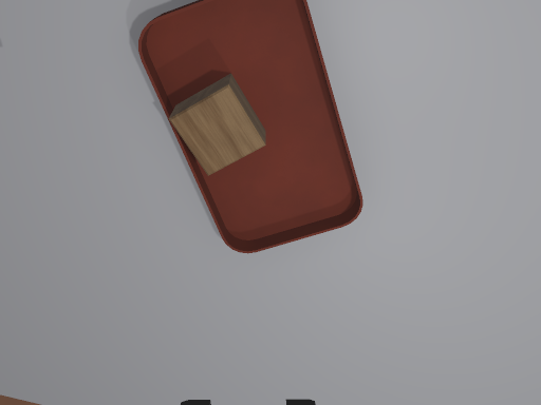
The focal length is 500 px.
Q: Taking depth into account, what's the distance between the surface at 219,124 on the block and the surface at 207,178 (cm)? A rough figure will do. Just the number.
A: 7
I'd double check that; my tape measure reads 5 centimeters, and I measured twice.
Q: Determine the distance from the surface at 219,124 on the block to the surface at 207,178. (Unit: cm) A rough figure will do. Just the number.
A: 5
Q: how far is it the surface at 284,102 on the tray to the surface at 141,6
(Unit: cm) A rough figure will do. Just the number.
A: 9
